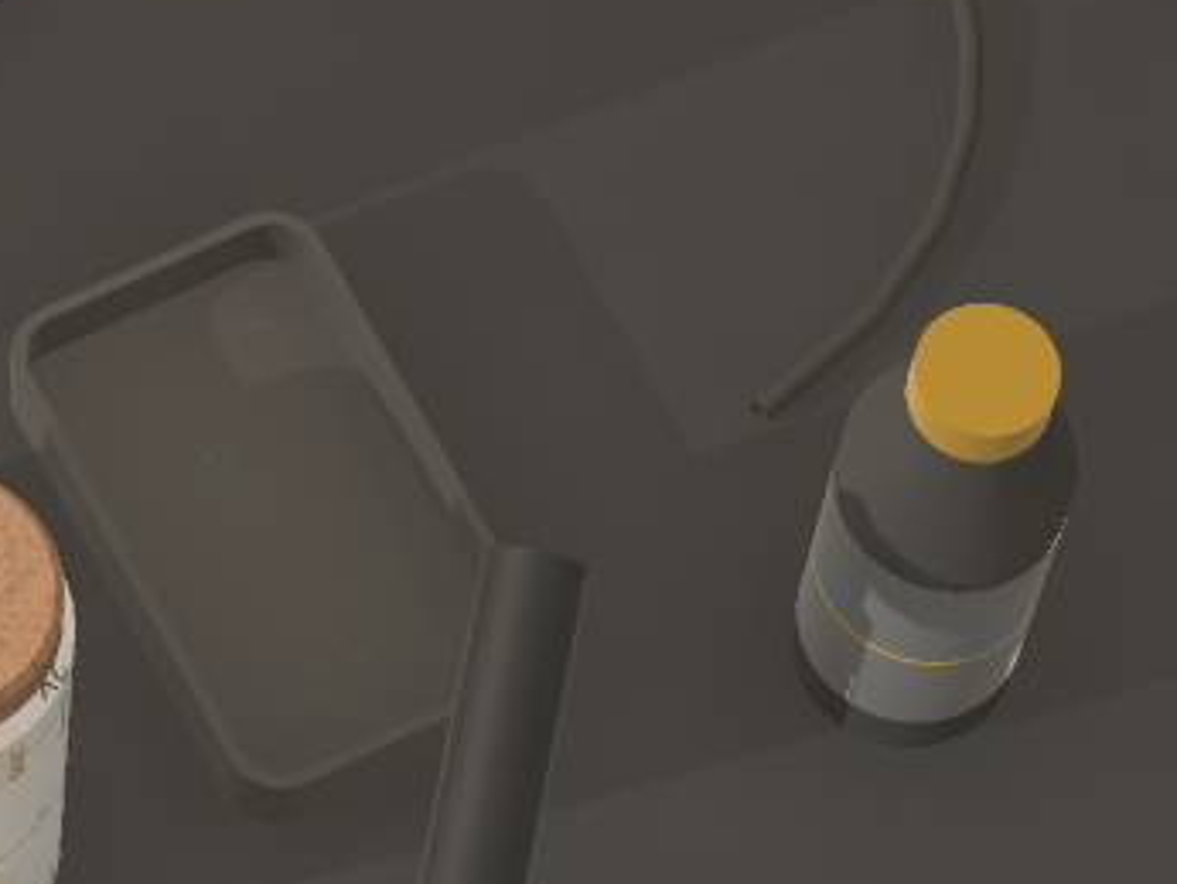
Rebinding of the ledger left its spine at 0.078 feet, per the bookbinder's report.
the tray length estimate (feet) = 0.4
